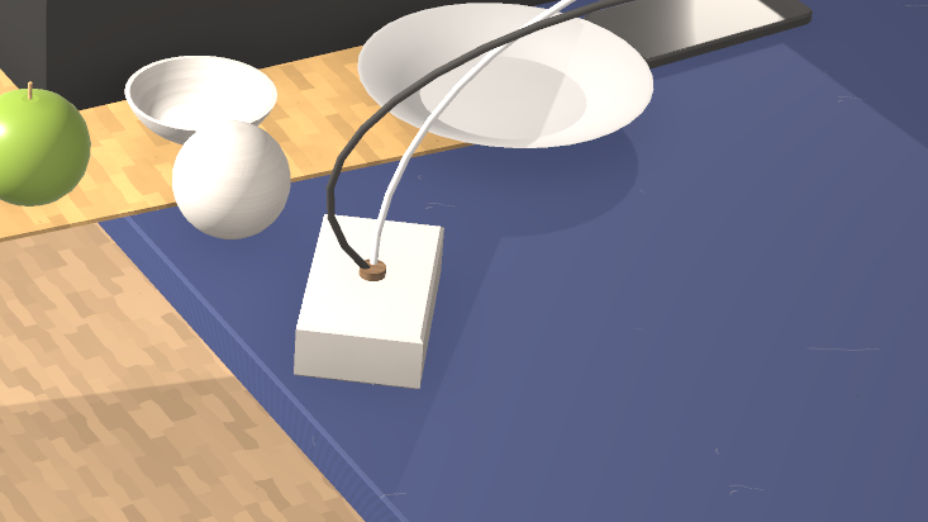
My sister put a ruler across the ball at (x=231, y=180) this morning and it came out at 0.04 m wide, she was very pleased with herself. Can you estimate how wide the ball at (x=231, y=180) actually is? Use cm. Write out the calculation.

Actual size = 4.0 cm (from the question)
So the width is 4.0 cm.
